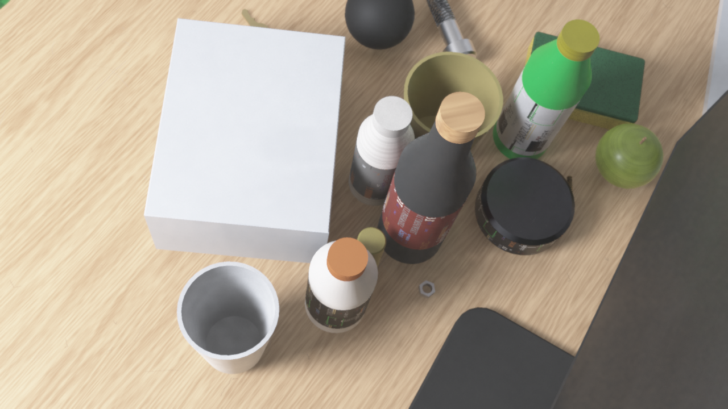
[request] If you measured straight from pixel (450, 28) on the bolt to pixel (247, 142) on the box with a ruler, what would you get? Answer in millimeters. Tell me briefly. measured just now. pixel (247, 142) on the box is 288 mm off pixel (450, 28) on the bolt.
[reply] Using the given value, 288 mm.
